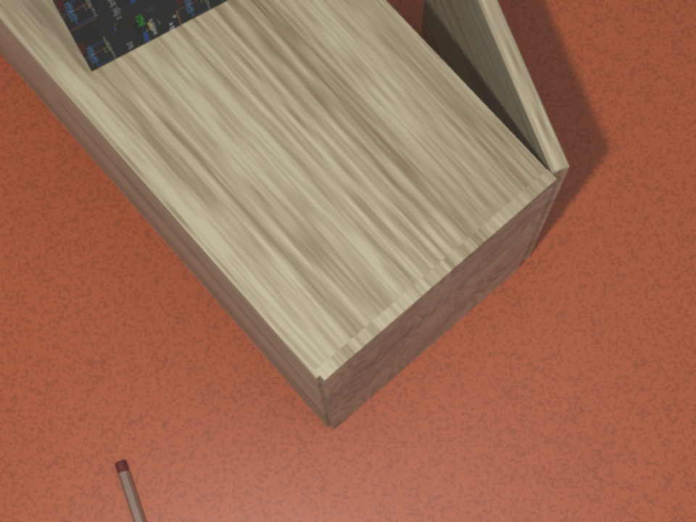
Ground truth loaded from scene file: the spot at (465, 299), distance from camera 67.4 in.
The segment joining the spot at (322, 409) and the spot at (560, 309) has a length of 14.2 in.
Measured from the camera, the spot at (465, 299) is 67.4 in away.
